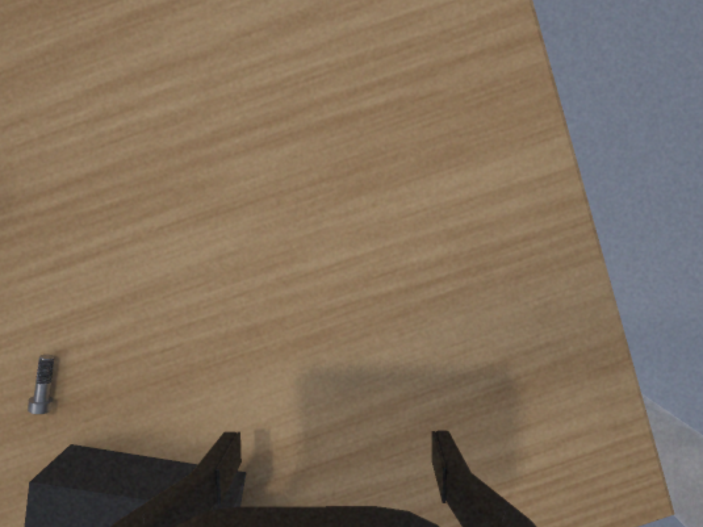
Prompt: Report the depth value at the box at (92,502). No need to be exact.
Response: The camera is 18 centimetres from the box at (92,502).

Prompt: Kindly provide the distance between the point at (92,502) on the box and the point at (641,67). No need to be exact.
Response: Roughly 118 centimetres.

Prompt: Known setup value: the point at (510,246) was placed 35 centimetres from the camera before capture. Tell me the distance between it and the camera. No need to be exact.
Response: 35 centimetres from the camera.

